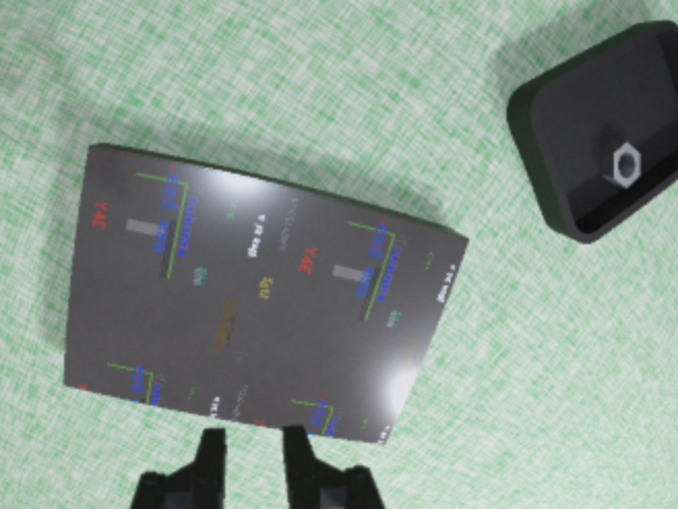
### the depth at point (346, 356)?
approximately 25.3 centimetres

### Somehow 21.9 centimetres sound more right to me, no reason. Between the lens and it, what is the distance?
approximately 25.3 centimetres

